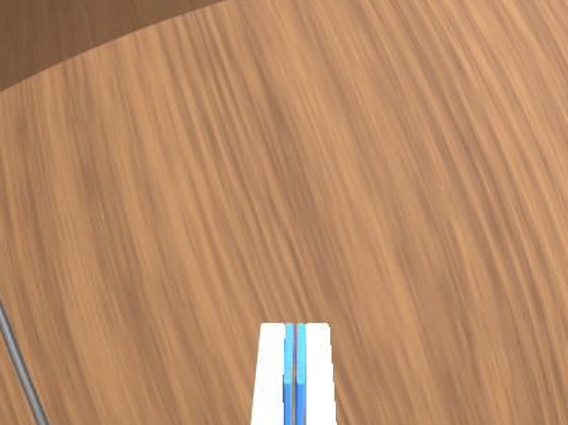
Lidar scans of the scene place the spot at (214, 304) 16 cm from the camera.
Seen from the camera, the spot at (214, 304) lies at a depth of 16 cm.
